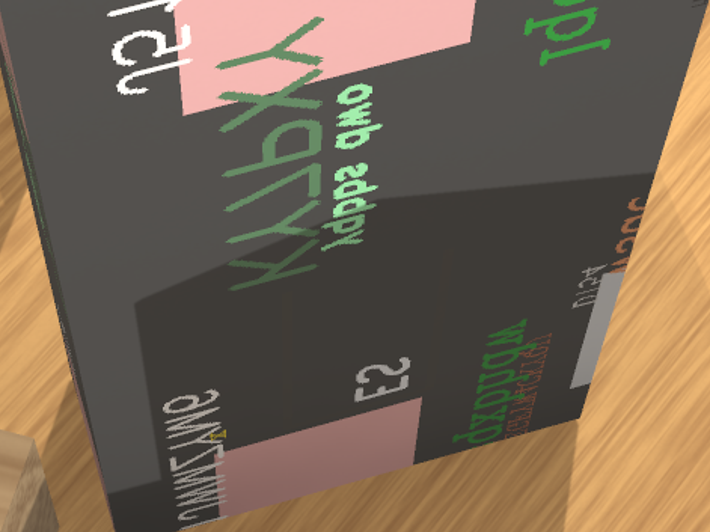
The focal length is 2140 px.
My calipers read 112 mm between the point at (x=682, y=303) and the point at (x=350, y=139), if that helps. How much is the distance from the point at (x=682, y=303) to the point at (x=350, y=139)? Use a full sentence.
The direct distance between the point at (x=682, y=303) and the point at (x=350, y=139) works out to 112 mm.
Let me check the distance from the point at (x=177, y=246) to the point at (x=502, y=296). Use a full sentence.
The 3D distance between the point at (x=177, y=246) and the point at (x=502, y=296) comes to 51 mm.
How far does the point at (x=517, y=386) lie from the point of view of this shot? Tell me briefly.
The depth at the point at (x=517, y=386) is 282 mm.
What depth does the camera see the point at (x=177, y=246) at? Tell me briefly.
The depth at the point at (x=177, y=246) is 217 mm.
